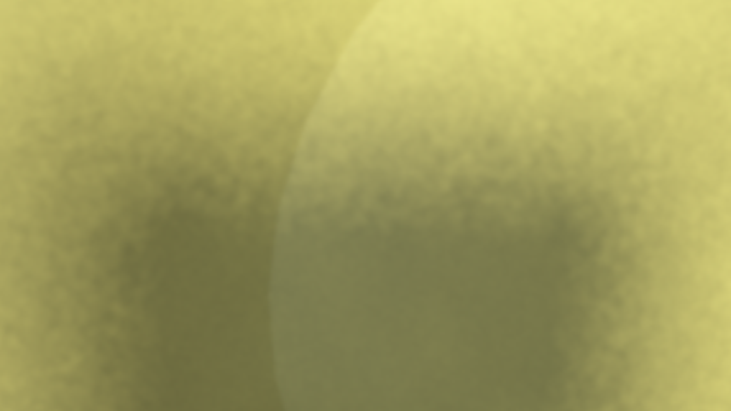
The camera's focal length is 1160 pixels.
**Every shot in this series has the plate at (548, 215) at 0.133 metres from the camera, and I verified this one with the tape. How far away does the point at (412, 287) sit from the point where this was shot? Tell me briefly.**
That's 0.137 metres.

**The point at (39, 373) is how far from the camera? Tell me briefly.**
The camera is 0.133 metres from the point at (39, 373).

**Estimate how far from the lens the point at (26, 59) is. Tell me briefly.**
The camera is 0.119 metres from the point at (26, 59).

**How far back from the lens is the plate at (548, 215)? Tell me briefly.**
The camera is 0.133 metres from the plate at (548, 215).

